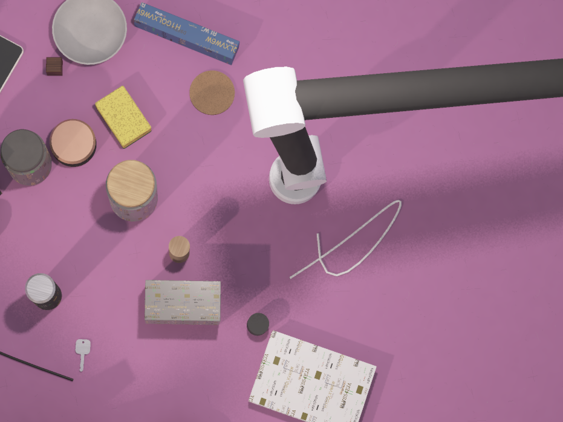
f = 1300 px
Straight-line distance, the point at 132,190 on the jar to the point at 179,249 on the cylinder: 0.5 feet.
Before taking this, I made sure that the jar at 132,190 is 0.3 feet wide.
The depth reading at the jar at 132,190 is 7.8 feet.
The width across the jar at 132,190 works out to 0.3 feet.
